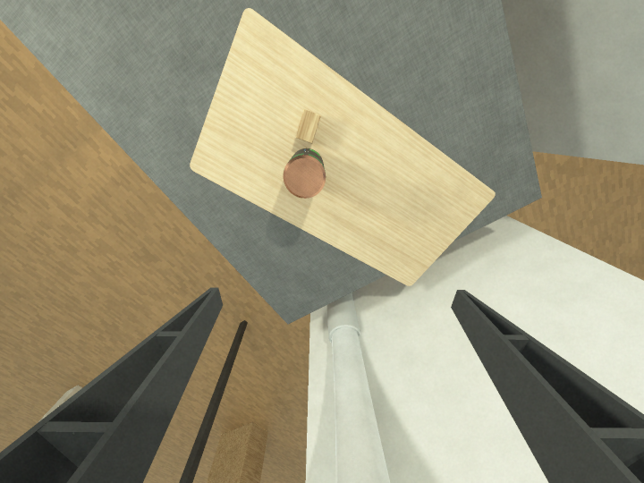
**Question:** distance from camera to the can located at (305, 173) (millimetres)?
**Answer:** The camera is separated from the can located at (305, 173) by 360 mm.

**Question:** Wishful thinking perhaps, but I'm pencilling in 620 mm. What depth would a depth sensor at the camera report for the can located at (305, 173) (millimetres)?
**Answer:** Measured from the camera, the can located at (305, 173) is 360 mm away.

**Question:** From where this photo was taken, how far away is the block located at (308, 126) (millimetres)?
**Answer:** The distance between the lens and the block located at (308, 126) is 416 mm.

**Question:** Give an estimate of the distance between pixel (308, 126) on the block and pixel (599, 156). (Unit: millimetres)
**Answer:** Pixel (308, 126) on the block and pixel (599, 156) are 644 mm apart.

